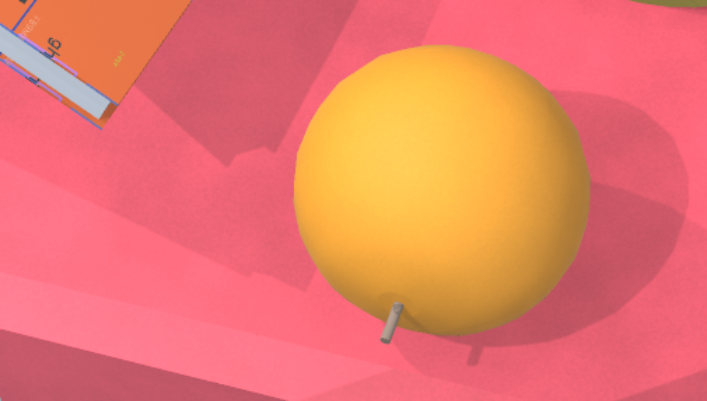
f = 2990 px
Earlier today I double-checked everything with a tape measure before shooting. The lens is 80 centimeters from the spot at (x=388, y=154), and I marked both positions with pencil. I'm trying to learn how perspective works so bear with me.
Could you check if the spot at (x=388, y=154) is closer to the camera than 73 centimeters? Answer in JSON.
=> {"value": false}
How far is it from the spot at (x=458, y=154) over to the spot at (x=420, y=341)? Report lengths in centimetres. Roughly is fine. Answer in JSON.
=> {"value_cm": 8}
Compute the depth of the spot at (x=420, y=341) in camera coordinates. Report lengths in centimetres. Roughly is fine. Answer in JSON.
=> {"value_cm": 86}
